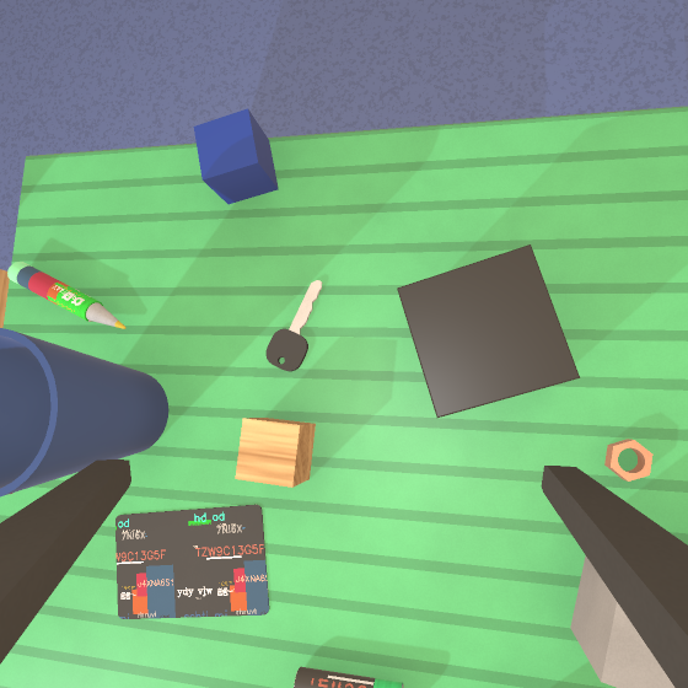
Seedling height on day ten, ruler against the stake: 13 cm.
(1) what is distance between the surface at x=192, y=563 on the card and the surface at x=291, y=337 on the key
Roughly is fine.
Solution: 13 cm
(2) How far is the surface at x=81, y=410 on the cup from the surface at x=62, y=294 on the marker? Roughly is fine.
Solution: 12 cm
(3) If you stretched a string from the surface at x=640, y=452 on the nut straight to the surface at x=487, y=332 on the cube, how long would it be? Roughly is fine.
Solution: 10 cm
